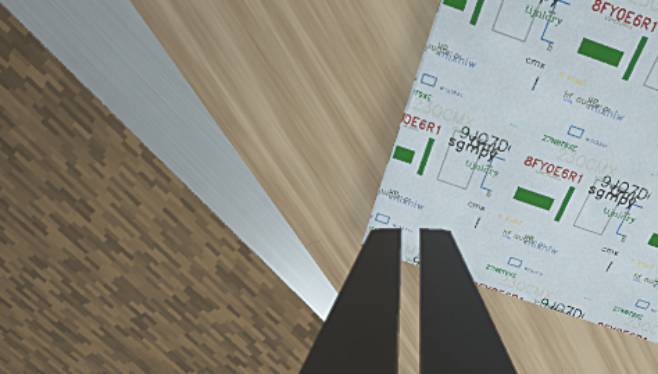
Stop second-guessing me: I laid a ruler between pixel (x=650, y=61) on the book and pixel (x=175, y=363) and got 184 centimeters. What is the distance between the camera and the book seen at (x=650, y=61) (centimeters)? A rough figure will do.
That's 13 centimeters.
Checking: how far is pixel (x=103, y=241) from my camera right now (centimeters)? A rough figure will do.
160 centimeters from the camera.
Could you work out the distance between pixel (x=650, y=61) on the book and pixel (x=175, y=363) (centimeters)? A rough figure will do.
184 centimeters, as you mentioned.
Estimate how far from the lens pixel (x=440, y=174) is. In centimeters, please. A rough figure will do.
Depth: 17 centimeters.
